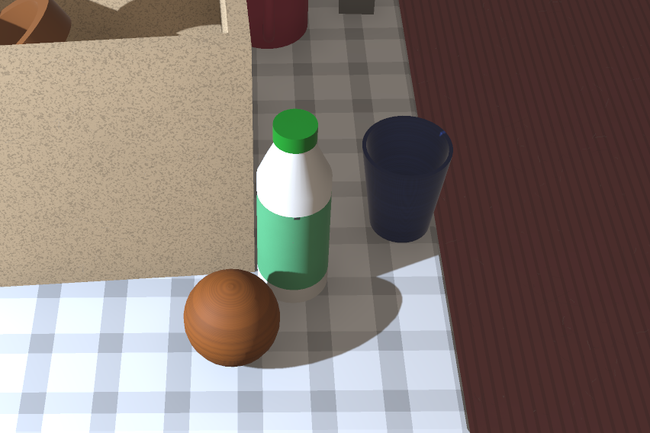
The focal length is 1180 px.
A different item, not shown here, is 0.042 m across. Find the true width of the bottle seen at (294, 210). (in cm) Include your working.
Depth ≈ 80.6 cm
Edge pixels: (257, 205), (330, 205)
Size in the image = 330 − 257 = 73 px
Actual size = depth × size in the image ÷ focal length = 80.6 × 73 ÷ 1180 = 5.0 cm
